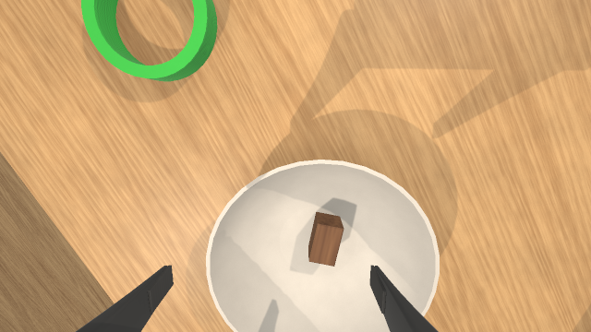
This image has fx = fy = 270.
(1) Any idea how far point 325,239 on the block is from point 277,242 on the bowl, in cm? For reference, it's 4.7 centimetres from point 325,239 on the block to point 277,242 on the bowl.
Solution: It comes to 4.7 centimetres.
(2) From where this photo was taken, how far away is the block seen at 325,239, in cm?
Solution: That's 19.3 centimetres.
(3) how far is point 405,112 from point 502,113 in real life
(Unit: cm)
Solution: It comes to 7.1 centimetres.
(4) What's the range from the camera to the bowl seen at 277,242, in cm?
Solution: That's 22.1 centimetres.
